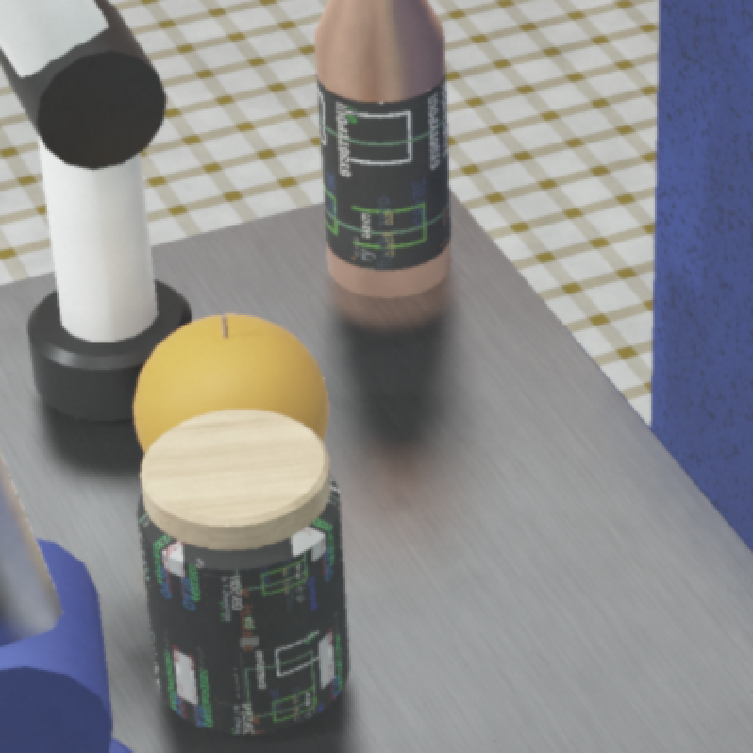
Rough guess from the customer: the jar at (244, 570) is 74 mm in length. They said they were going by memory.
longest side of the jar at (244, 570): 122 mm.
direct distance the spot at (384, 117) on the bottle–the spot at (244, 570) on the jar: 298 mm.
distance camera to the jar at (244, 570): 1095 mm.
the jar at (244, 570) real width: 73 mm.
